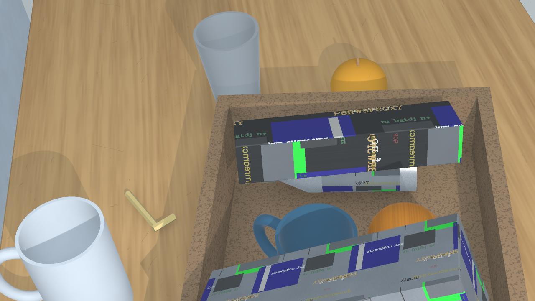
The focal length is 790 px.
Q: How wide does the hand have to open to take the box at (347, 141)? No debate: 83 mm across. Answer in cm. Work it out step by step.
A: Physical size ≈ 8.3 cm (as stated)
Answer: 8.3 cm
